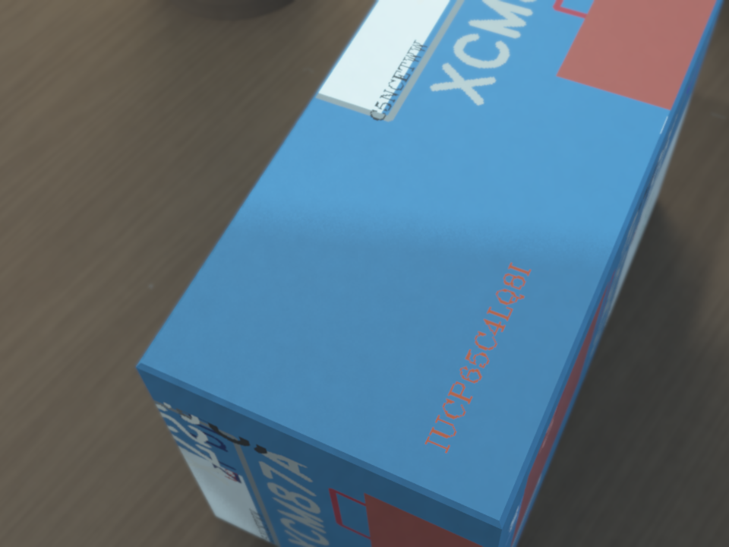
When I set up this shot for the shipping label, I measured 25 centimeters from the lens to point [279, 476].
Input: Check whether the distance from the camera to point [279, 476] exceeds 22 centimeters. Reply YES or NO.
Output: YES
